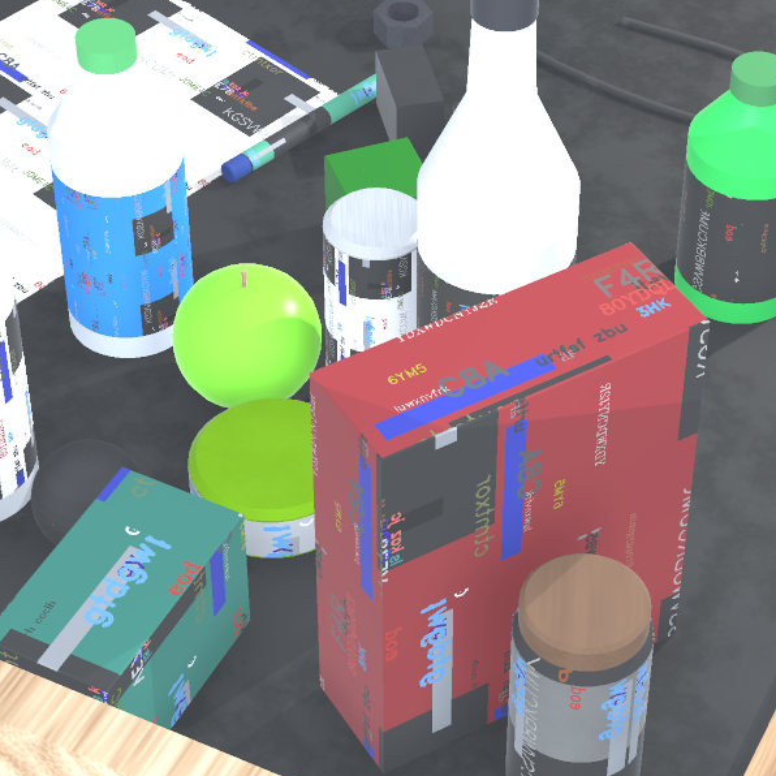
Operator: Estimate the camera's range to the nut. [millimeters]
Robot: around 1555 mm
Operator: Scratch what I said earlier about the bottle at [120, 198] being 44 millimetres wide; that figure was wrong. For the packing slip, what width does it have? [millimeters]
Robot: around 67 mm
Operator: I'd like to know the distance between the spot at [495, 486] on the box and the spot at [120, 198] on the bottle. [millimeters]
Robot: around 311 mm
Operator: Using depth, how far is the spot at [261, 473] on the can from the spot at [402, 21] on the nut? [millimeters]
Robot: around 407 mm
